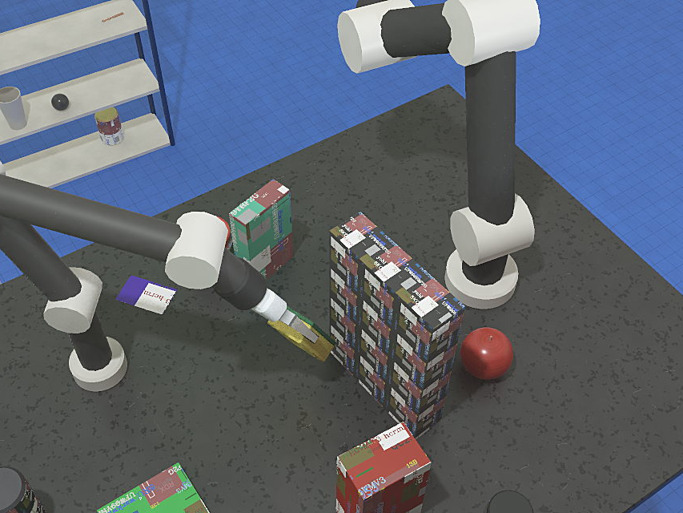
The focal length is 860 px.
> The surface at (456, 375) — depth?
Its depth is about 134.4 centimetres.
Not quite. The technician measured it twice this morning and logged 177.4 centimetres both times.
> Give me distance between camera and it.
No need to estimate: it's 177.4 centimetres.
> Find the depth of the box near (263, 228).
It's 179.3 centimetres away.
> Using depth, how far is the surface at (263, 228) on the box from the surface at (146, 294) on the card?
I get 31.5 centimetres.
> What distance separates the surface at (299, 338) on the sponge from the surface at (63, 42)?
212.2 centimetres
